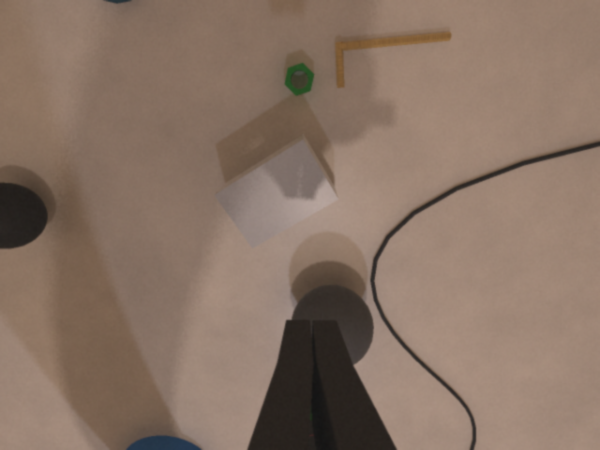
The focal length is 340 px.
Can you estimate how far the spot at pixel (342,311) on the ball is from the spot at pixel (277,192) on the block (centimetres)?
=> 8.4 cm
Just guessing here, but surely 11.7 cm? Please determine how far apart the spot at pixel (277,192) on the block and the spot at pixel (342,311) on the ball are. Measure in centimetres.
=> 8.4 cm
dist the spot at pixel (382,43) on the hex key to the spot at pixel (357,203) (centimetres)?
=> 9.8 cm
